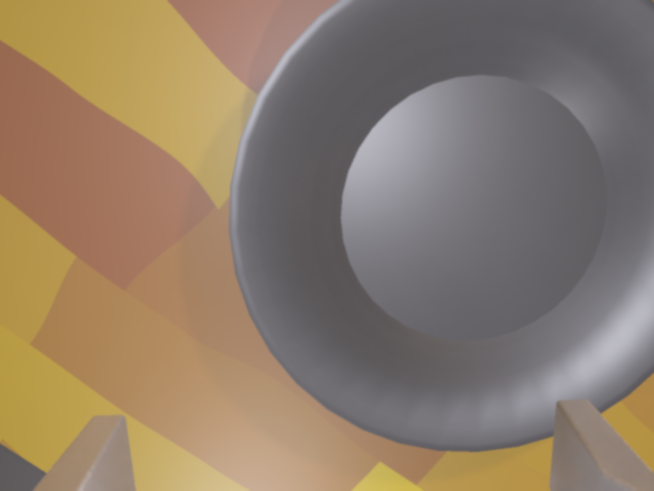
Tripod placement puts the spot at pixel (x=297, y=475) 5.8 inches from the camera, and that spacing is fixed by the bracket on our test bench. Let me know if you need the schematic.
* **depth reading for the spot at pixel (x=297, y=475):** 5.8 inches.
